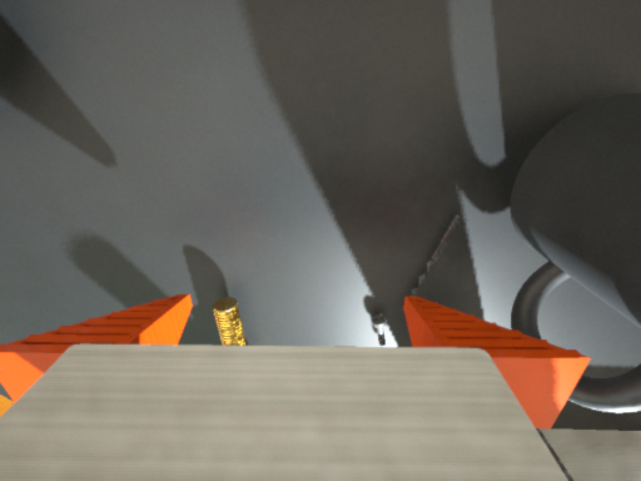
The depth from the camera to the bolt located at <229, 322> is 146 mm.
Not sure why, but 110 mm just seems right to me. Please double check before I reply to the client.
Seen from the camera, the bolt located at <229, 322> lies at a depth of 146 mm.
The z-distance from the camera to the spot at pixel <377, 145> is 123 mm.
